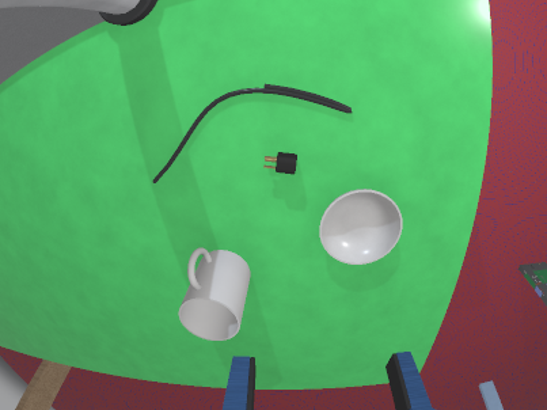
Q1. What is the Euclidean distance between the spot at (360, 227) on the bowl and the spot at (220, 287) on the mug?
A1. 22.3 cm.

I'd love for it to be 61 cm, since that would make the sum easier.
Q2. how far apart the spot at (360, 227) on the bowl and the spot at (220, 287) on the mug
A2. 22.3 cm.

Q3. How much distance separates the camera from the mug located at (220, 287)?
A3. 38.1 cm.

